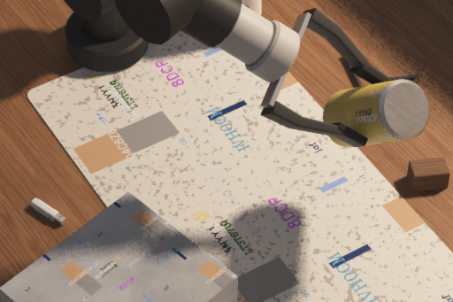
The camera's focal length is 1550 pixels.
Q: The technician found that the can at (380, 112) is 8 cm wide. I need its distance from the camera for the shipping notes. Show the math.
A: Physical size ~ 8.0 cm (given)
Edge pixels: (372, 84), (379, 142)
Size in pixels = sqrt((379 - 372)**2 + (142 - 84)**2) = 58 px
Depth = focal length * physical size / size in pixels = 1550 * 8.0 / 58 = 213.8 cm
